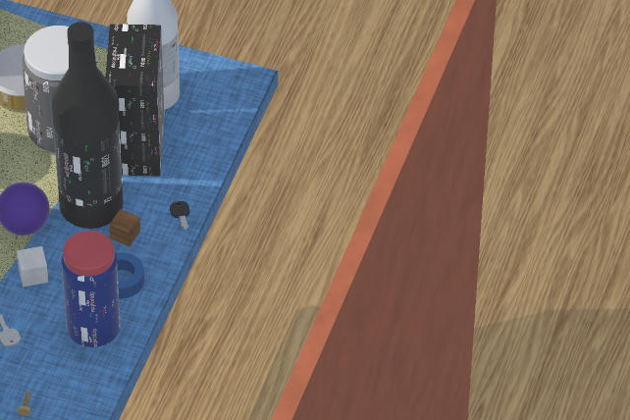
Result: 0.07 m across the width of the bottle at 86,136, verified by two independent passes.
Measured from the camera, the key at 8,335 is 3.79 m away.
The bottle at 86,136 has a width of 0.07 m.
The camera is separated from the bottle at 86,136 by 3.77 m.
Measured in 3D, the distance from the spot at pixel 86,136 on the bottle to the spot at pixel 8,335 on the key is 0.23 m.
